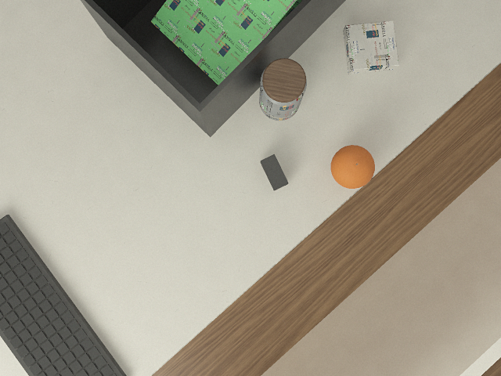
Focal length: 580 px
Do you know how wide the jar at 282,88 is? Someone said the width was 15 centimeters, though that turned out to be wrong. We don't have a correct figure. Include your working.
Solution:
Depth ~ 90.5 cm
Edge pixels: (260, 87), (304, 91)
Size in pixels = sqrt((304 - 260)**2 + (91 - 87)**2) = 44 px
Actual size = depth * size in pixels / focal length = 90.5 * 44 / 580 = 6.9 cm
